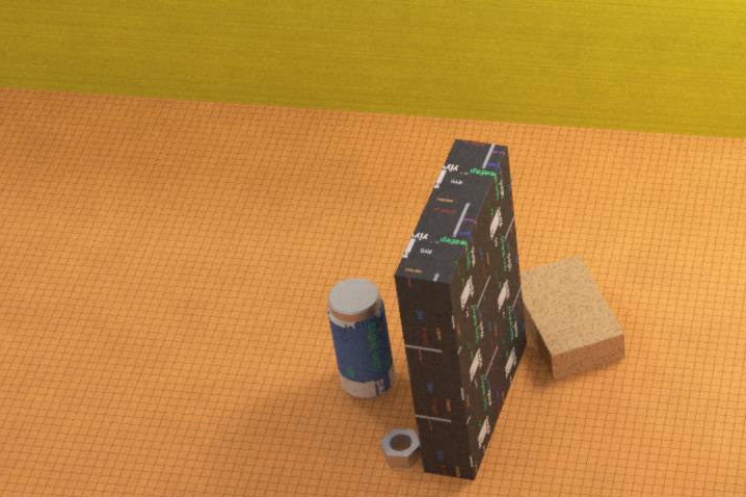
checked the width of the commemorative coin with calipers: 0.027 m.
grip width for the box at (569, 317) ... 0.1 m
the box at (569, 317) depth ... 2.53 m
